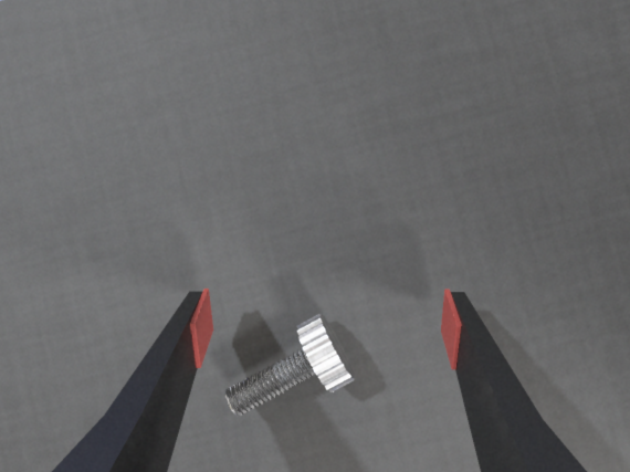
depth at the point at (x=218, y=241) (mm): 197
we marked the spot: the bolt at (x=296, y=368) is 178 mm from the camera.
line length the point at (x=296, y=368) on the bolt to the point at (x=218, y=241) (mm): 53
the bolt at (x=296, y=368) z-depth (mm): 178
